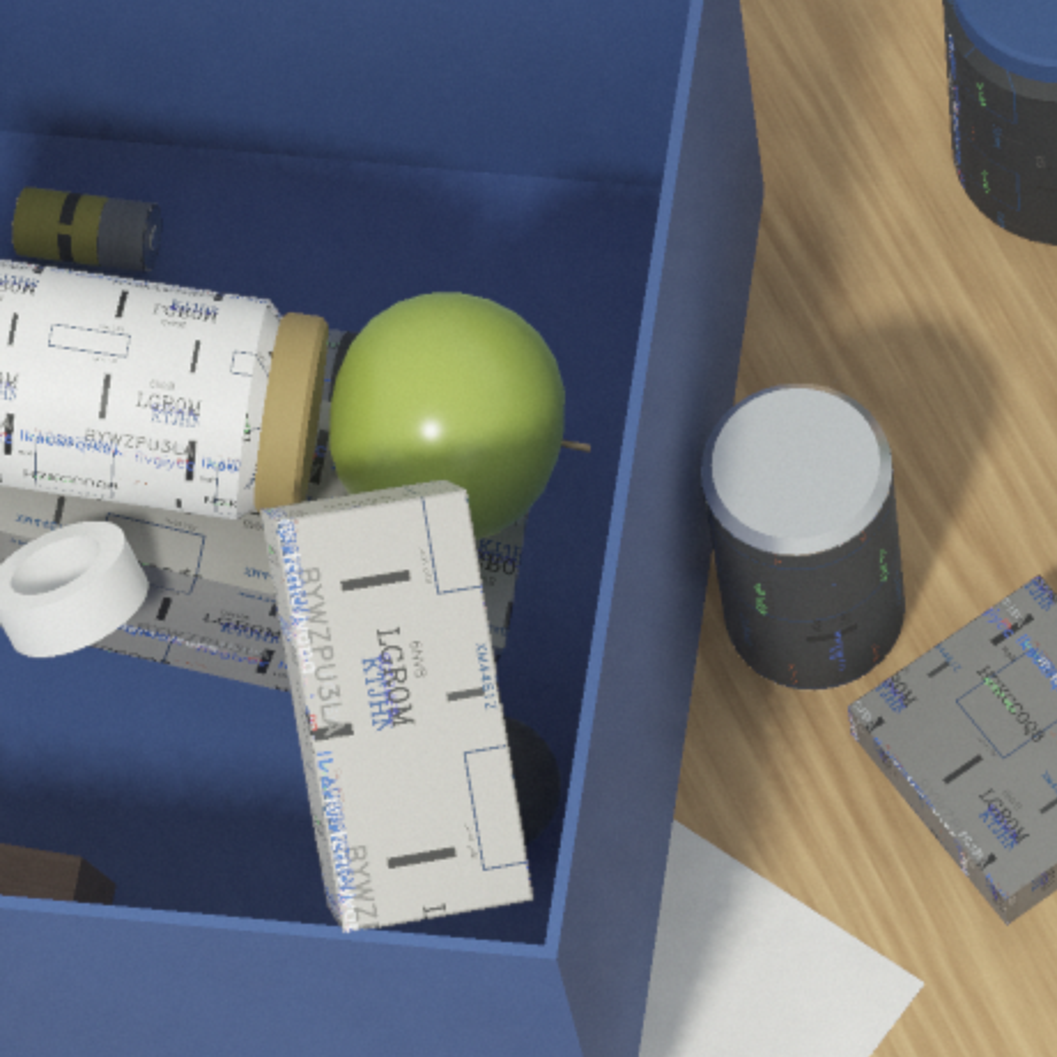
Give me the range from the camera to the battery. The distance between the lens and the battery is 1.98 m.
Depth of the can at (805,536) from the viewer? The distance from the camera to the can at (805,536) is 1.82 m.
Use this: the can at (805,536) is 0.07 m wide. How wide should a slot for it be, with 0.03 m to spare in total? Going by the figure you gave, it's 0.1 m.
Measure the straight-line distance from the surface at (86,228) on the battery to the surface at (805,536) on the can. Measured in 3D, the distance from the surface at (86,228) on the battery to the surface at (805,536) on the can is 0.37 m.
